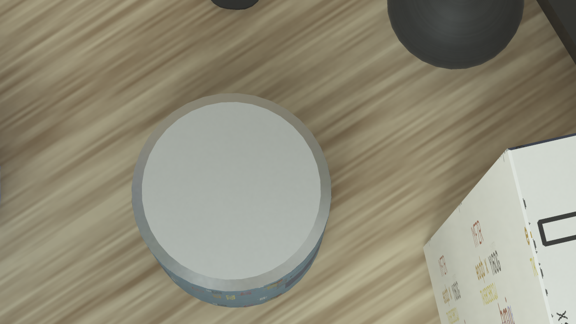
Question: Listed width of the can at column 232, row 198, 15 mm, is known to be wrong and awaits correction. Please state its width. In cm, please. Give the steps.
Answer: Distance ≈ 73.2 cm
Edges: (150, 251), (319, 145)
Size in pixels = √((319 − 150)² + (251 − 145)²) = 199 px
Focal length ≈ 1980 px
True size = distance × size in pixels ÷ focal length = 73.2 × 199 ÷ 1980 = 7.4 cm
